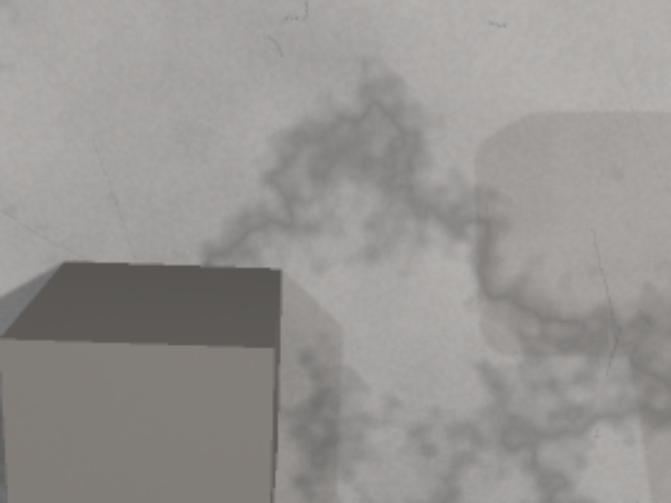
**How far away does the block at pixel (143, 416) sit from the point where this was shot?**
about 141 mm

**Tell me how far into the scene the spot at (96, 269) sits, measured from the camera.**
about 172 mm

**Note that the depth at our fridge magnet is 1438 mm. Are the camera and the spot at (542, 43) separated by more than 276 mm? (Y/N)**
N

